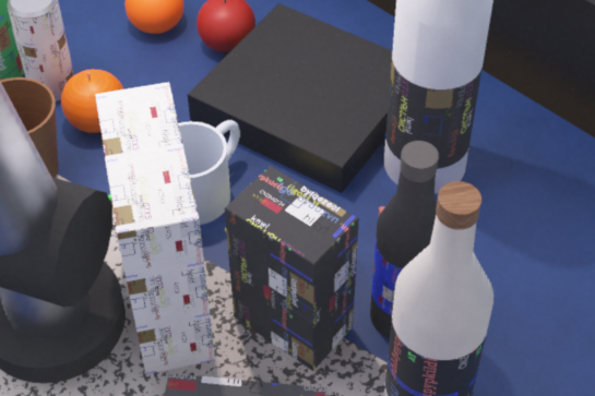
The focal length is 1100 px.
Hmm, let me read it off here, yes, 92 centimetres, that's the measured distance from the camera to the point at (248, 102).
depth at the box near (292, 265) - 71.2 centimetres
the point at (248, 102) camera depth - 92 centimetres
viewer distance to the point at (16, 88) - 88.3 centimetres
